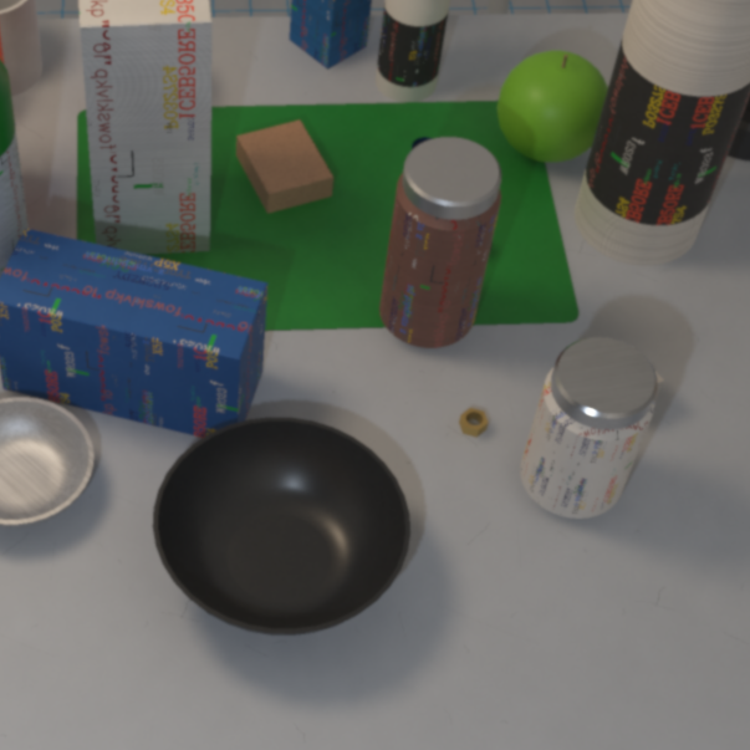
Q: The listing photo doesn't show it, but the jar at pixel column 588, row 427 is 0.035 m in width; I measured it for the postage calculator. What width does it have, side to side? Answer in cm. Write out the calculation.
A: True span = 3.5 cm (given)
Answer: 3.5 cm
